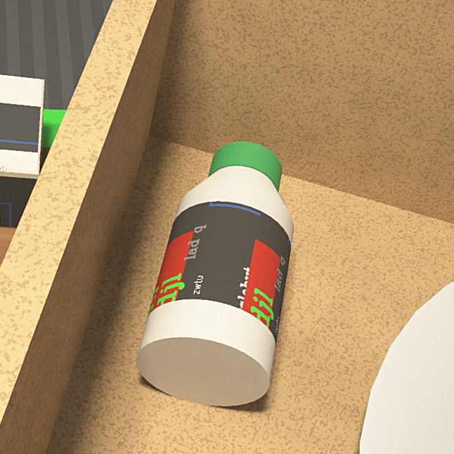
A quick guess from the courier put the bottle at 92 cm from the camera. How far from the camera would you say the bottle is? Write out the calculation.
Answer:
Actual size ≈ 4.5 cm
Edges: (164, 256), (284, 289)
Apparent size = √((284 − 164)² + (289 − 256)²) = 124 px
Focal length ≈ 780 px
Distance = focal length × actual size ÷ apparent size = 780 × 4.5 ÷ 124 = 28.3 cm
